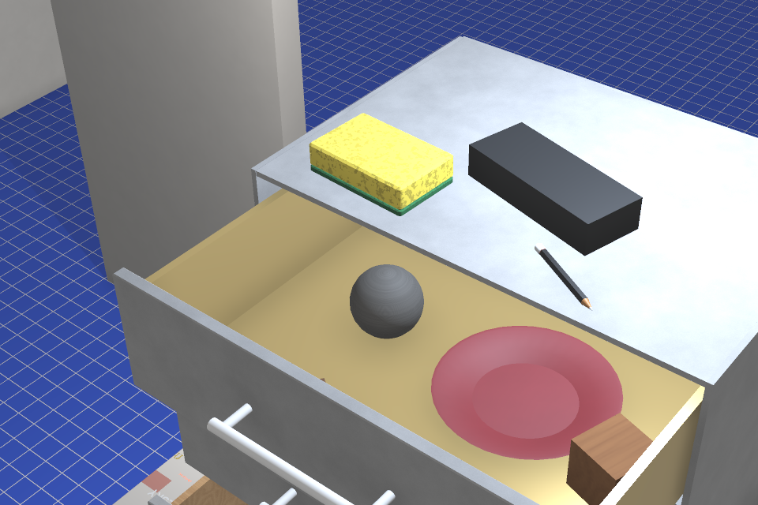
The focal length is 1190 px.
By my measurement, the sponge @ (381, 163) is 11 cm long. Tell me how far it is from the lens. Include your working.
True span ~ 11.0 cm (given)
Endpoints: (324, 135), (437, 191)
Span in the image = sqrt((437 - 324)**2 + (191 - 135)**2) = 126 px
Distance from the camera = focal length * true span / span in the image = 1190 * 11.0 / 126 = 103.9 cm
